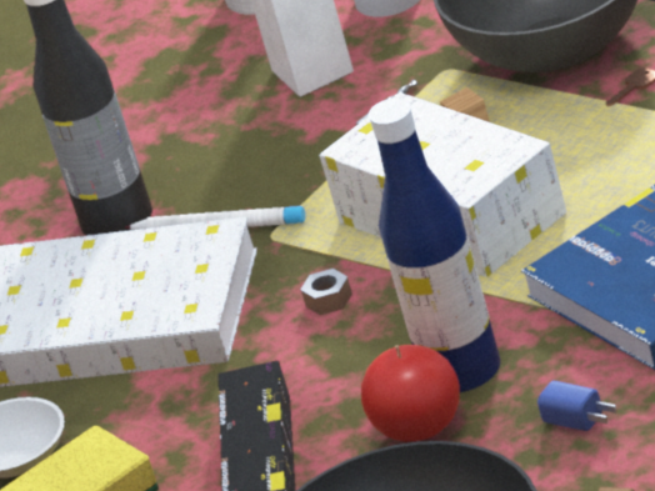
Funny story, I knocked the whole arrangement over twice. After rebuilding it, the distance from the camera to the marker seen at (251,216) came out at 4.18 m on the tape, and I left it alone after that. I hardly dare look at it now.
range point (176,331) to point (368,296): 0.2 m
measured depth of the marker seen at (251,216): 4.18 m
